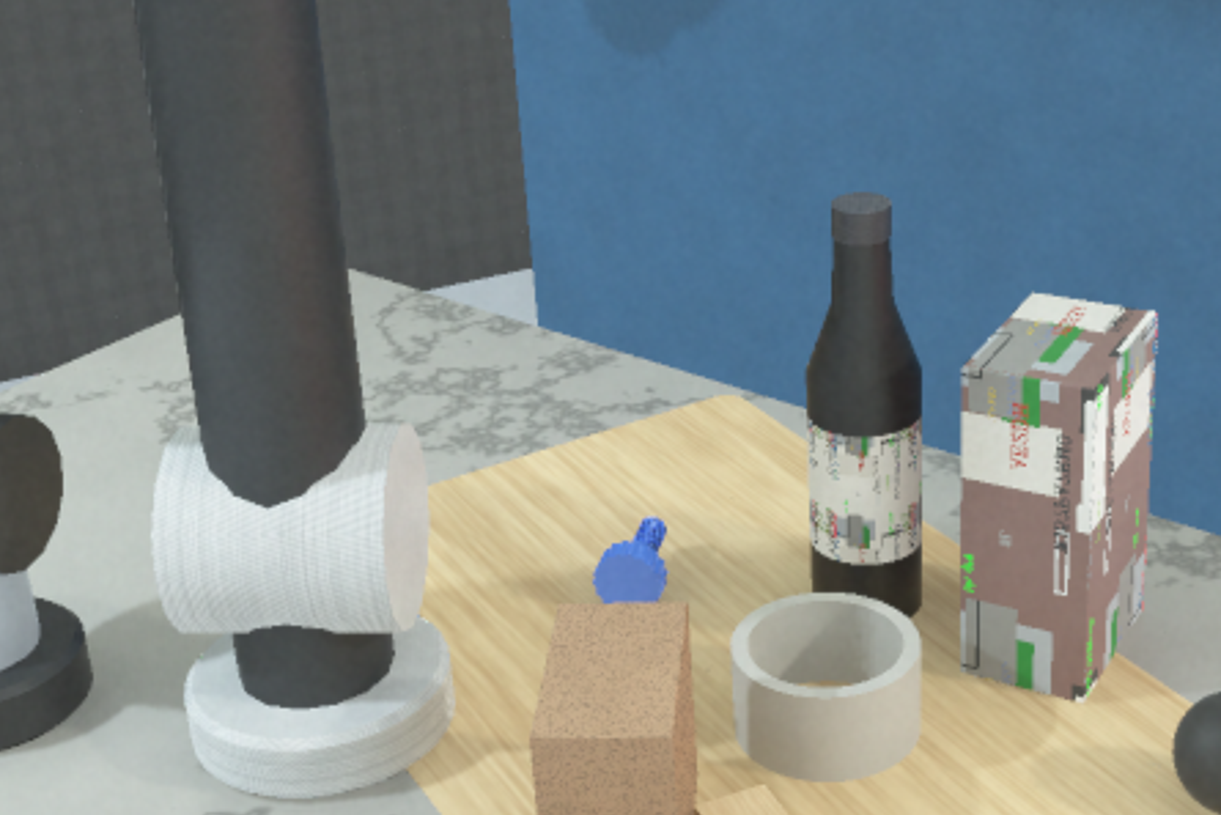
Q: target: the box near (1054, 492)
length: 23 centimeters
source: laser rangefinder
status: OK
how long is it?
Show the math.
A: Real size ~ 23.0 cm, as given
Answer: 23.0 cm
